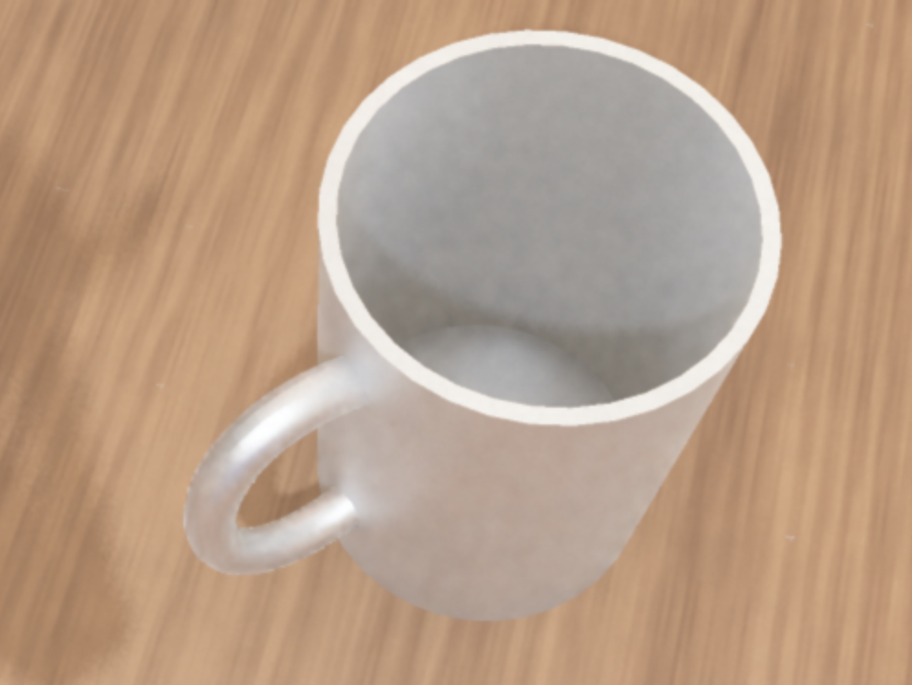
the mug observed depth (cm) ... 32.3
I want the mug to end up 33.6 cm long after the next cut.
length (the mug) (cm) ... 12.6
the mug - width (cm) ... 7.2
